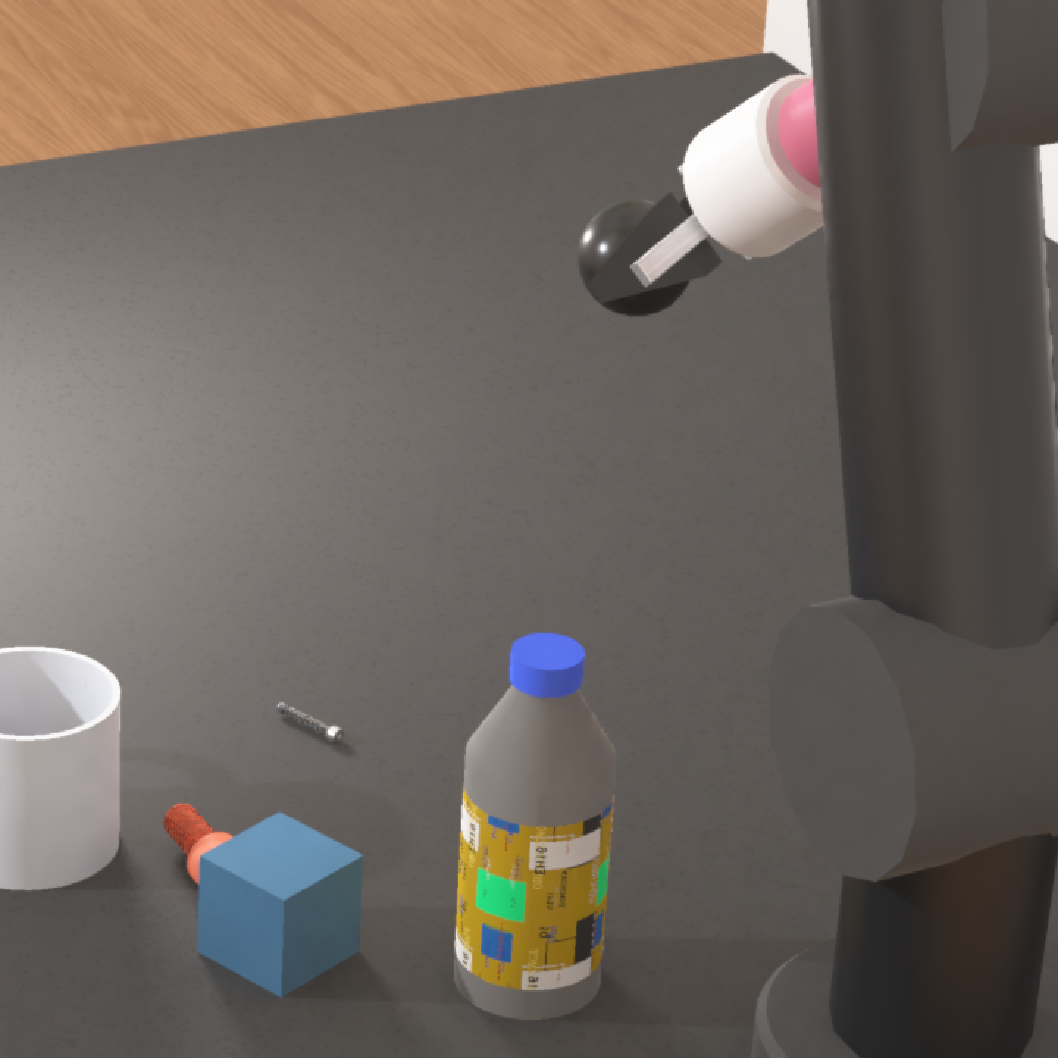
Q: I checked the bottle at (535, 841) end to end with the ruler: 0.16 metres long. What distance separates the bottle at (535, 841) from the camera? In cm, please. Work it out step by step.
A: Physical size = 16.0 cm, as given
Edges: (523, 1019), (549, 633)
Size in the image = sqrt((549 - 523)^2 + (1019 - 633)^2) = 387 px
Focal length: about 4050 px
Distance from the camera = focal length * physical size / size in the image = 4050 * 16.0 / 387 = 167.4 cm
